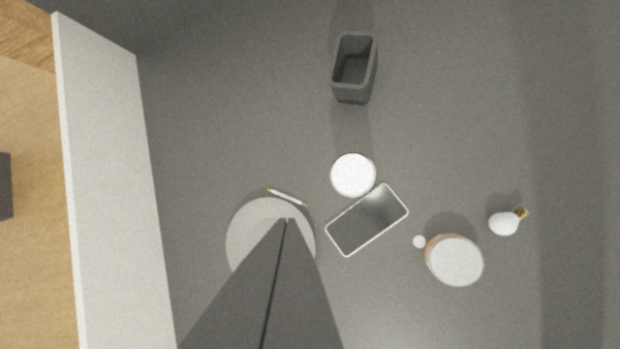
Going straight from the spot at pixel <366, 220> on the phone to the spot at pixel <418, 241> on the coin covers 10.2 centimeters.
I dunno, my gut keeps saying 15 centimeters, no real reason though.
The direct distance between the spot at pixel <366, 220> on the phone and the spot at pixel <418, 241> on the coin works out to 10.2 centimeters.
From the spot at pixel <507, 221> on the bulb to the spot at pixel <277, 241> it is 43.4 centimeters.
